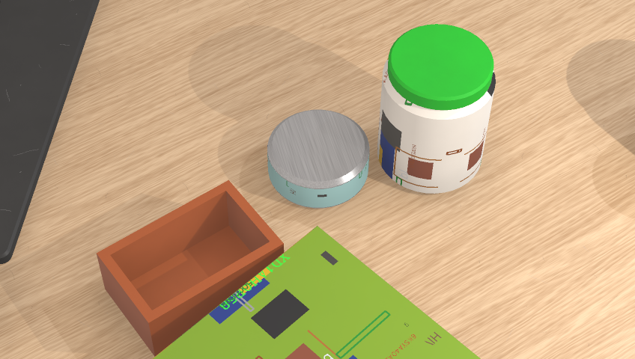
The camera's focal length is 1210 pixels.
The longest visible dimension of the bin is 5 inches.
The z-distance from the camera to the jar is 36.5 inches.
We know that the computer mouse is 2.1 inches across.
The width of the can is 3.3 inches.
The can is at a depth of 39 inches.
